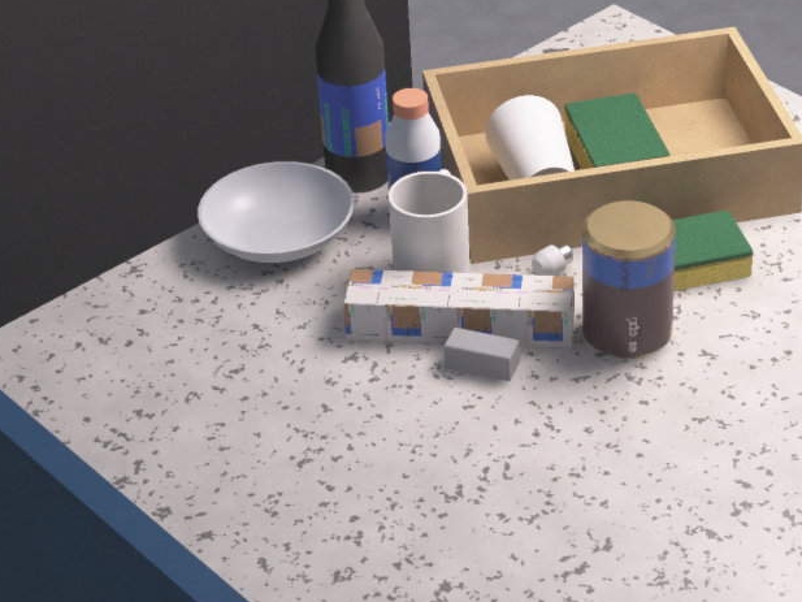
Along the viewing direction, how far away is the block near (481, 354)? Somewhere near 1.71 metres.
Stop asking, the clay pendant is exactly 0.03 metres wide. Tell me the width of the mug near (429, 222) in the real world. My estimate is 0.06 metres.
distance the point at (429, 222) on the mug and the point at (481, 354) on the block 0.12 metres or so.
